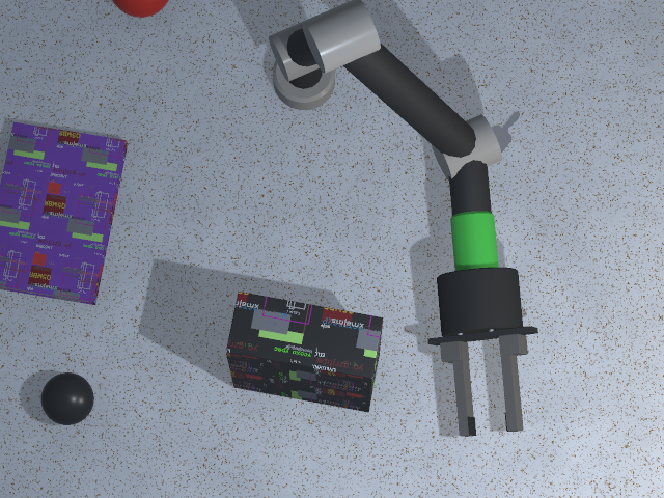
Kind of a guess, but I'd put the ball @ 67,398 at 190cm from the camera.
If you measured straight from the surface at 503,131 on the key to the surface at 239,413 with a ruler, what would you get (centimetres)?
43
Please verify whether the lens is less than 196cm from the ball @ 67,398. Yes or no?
No.
